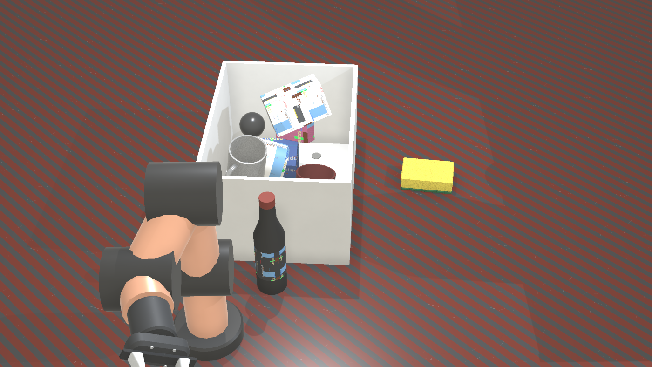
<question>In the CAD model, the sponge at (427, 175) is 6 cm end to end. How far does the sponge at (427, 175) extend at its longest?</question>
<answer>From what you told me, 6 cm.</answer>
